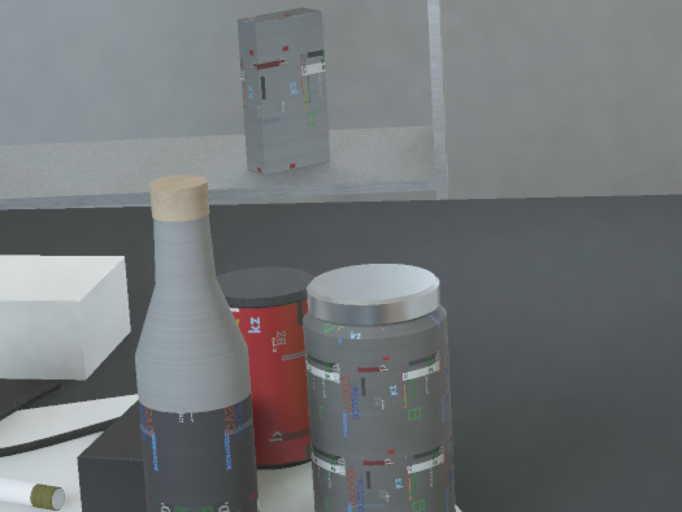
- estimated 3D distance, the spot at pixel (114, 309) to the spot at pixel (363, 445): 0.46 metres
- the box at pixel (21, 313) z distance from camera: 1.74 metres
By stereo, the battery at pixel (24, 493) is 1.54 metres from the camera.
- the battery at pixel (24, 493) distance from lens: 1.54 metres
